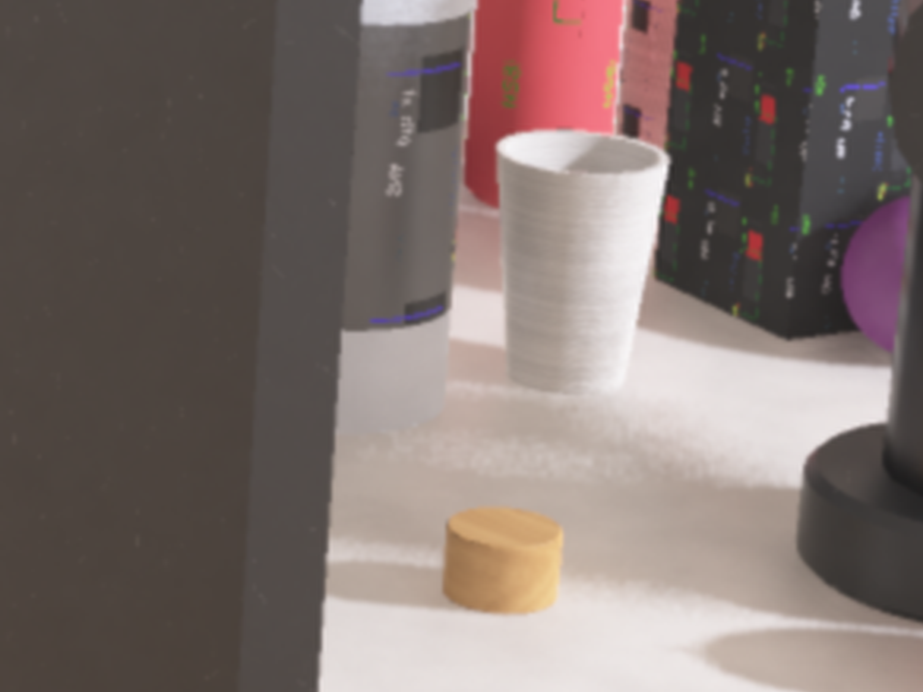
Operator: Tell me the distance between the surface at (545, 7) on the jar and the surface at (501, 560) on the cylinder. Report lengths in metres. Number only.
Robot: 0.49
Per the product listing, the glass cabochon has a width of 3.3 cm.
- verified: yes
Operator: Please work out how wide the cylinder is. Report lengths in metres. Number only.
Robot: 0.04
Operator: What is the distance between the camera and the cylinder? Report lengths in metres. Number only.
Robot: 1.27
